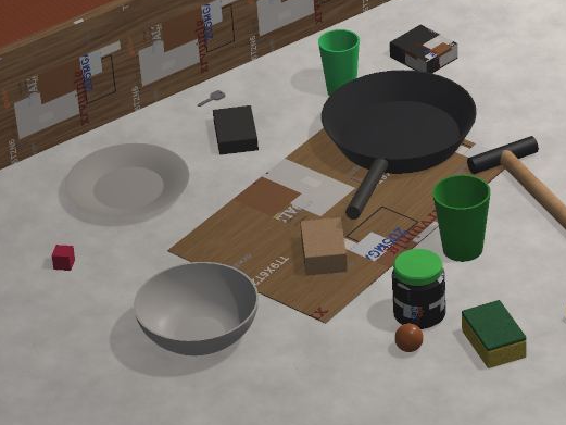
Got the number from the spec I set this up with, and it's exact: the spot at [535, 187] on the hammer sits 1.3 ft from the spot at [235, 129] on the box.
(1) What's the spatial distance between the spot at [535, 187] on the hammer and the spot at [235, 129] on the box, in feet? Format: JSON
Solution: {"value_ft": 1.3}
